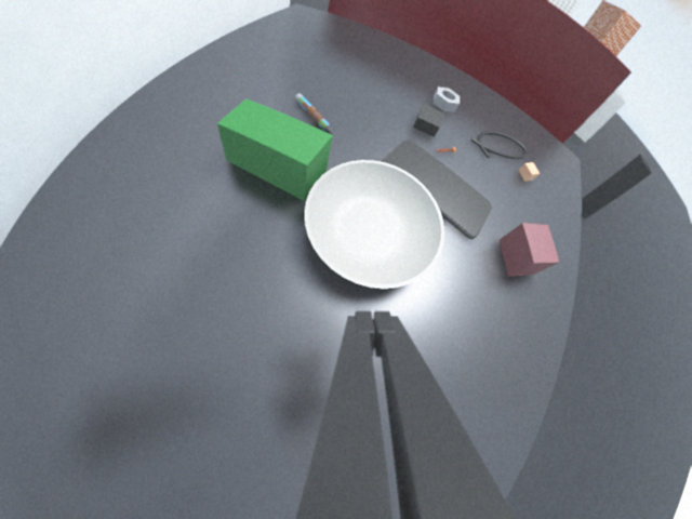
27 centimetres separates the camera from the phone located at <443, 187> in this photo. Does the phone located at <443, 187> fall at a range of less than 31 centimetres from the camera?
yep
